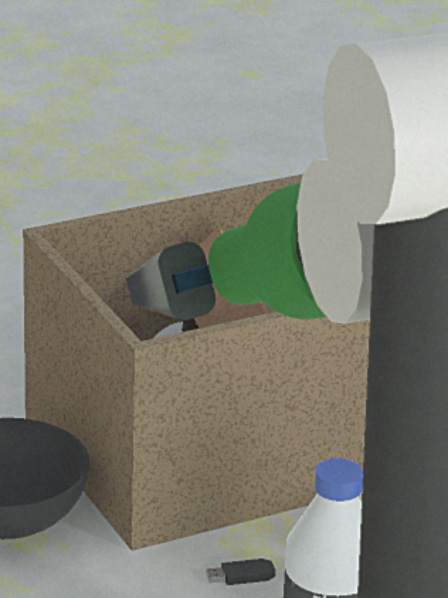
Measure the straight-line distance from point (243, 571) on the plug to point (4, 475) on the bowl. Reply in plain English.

Somewhere around 21.3 cm.

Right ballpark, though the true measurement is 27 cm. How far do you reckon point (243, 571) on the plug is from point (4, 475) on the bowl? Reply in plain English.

That's given as 27 cm.

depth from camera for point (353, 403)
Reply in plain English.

The camera is 227.1 cm from point (353, 403).

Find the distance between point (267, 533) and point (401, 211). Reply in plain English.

97 cm

